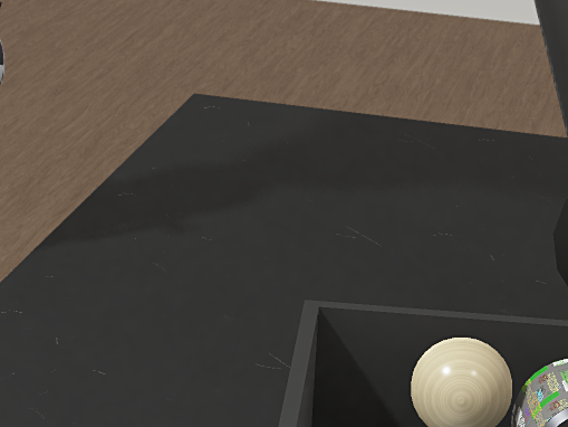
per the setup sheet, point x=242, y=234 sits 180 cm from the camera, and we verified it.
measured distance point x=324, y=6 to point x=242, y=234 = 460.4 cm
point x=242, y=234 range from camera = 180 cm
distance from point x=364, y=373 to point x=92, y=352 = 30.8 cm
